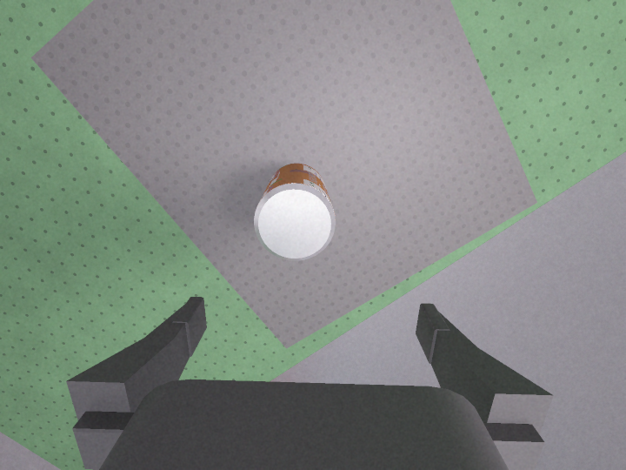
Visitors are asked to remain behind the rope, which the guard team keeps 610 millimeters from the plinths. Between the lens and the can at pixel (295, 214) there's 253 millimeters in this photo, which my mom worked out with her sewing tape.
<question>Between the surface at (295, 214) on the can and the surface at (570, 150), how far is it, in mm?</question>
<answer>about 338 millimeters</answer>
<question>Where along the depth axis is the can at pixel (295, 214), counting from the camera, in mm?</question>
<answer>253 millimeters</answer>
